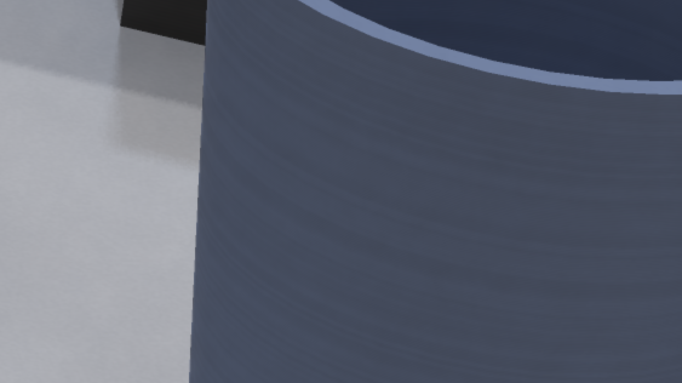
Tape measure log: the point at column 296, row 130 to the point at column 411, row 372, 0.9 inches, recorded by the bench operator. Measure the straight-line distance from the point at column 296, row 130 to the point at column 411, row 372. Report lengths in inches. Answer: 0.9 inches
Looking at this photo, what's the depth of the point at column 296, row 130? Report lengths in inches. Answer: Around 15.4 inches
